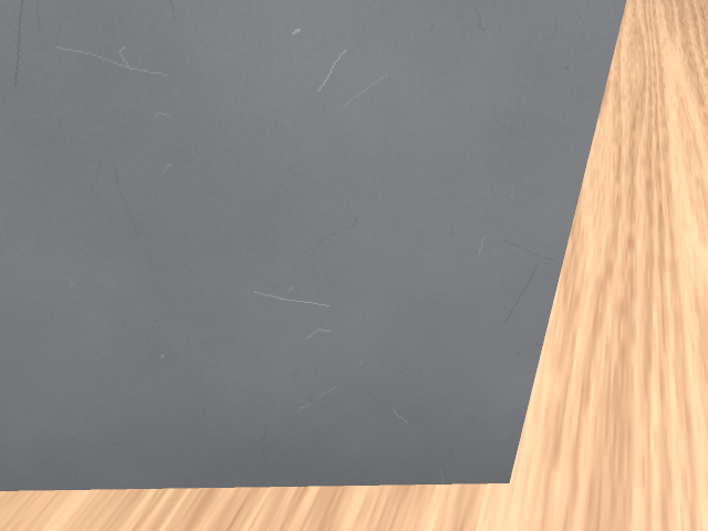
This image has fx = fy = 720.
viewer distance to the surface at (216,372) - 0.175 m
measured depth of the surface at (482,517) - 0.193 m
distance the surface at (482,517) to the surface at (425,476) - 0.019 m
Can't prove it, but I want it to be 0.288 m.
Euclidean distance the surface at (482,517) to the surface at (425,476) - 0.019 m
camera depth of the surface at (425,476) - 0.2 m
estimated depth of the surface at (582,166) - 0.151 m
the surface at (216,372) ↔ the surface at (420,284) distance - 0.054 m
